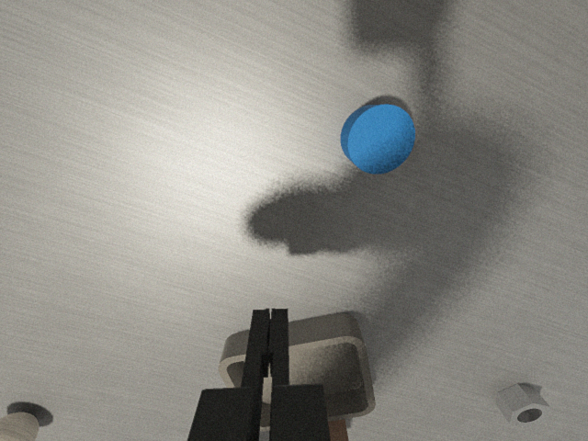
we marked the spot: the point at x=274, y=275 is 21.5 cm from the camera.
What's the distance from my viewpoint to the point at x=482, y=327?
Roughly 24.4 cm

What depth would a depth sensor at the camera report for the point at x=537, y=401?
Roughly 26.4 cm

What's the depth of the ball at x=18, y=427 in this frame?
Roughly 26.3 cm

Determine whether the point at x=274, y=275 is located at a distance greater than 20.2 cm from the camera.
Yes

